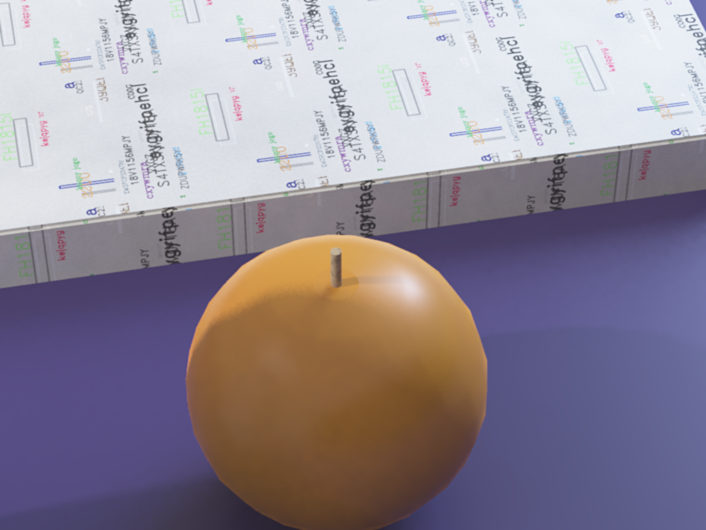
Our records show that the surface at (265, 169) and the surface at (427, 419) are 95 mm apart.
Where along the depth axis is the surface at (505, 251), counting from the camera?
That's 447 mm.
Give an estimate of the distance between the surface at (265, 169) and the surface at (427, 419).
It's 95 mm, as stated.
